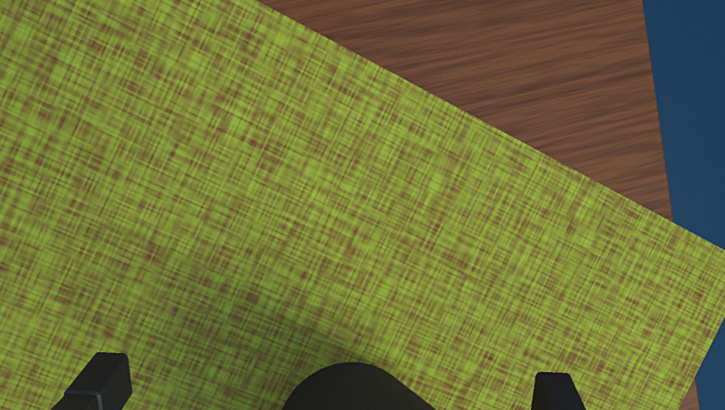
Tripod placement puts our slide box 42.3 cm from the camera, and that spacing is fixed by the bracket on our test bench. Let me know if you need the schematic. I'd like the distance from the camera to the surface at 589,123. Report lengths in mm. 286 millimeters.
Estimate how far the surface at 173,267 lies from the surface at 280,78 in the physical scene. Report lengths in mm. 91 millimeters.
